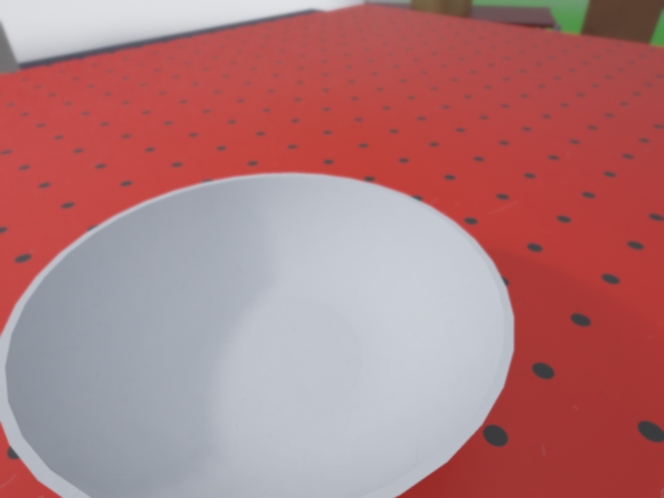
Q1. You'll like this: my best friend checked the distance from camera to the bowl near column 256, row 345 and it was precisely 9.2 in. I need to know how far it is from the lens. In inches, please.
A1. 9.2 in.

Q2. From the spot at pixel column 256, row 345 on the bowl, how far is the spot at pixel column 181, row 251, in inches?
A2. 2.9 in.

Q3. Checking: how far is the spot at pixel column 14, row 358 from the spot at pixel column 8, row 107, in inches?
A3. 19.2 in.

